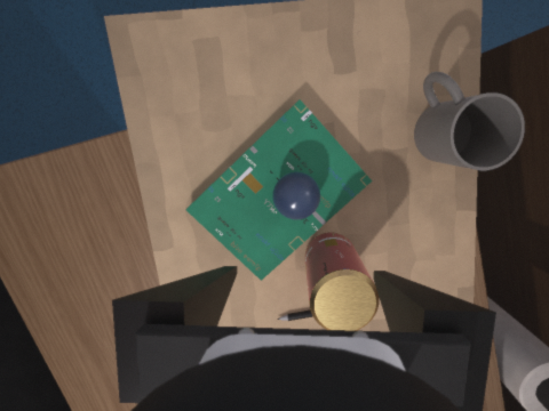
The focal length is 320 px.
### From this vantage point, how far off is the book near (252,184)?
About 375 millimeters.

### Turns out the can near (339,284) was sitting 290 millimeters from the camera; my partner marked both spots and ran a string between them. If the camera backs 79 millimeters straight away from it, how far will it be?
369 millimeters.

